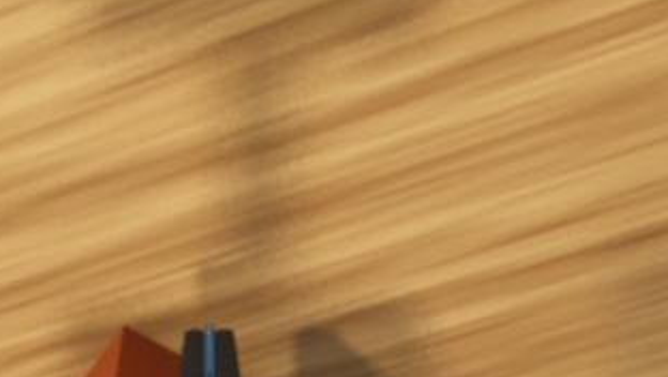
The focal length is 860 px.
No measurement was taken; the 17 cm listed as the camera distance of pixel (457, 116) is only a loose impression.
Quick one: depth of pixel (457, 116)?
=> 19.7 cm
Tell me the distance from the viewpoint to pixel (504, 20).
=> 18.9 cm
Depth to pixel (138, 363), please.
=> 20.1 cm
